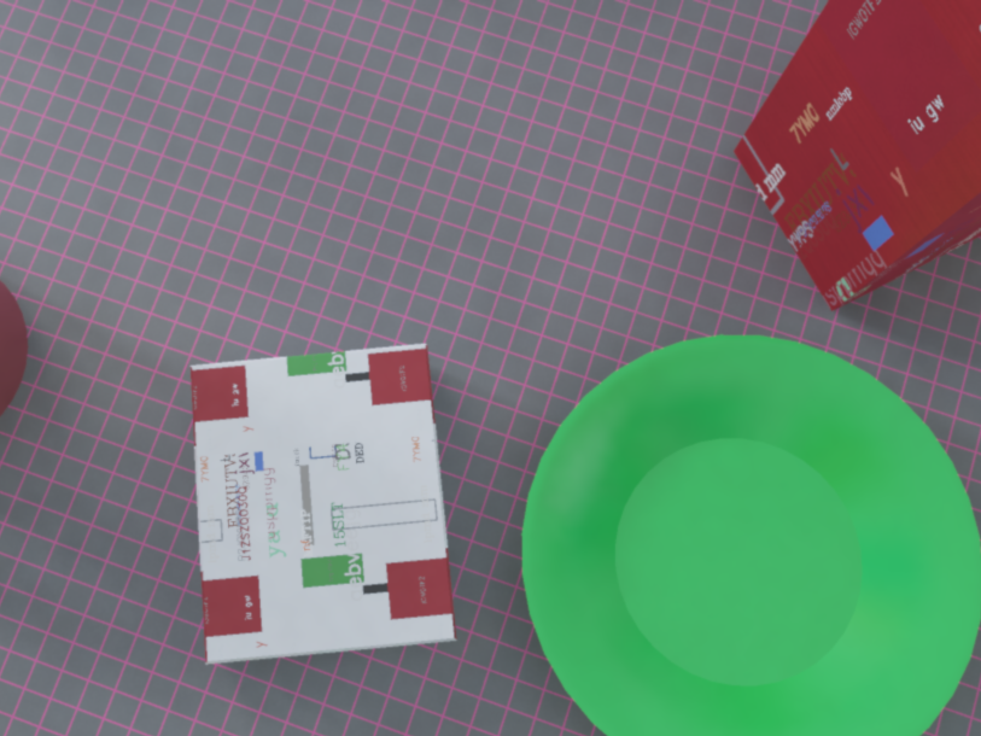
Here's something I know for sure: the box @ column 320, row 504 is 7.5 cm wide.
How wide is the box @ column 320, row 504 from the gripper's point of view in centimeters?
7.5 cm

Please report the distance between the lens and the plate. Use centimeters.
36.6 cm

